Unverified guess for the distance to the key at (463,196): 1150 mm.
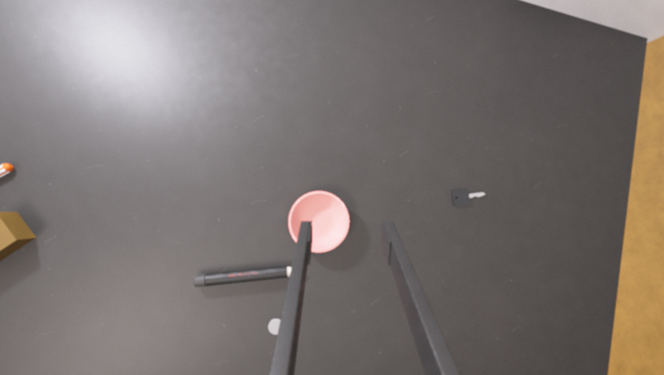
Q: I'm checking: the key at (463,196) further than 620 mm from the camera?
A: No
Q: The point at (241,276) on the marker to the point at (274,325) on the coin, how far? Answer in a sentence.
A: The vector from the point at (241,276) on the marker to the point at (274,325) on the coin has a length of 83 mm.
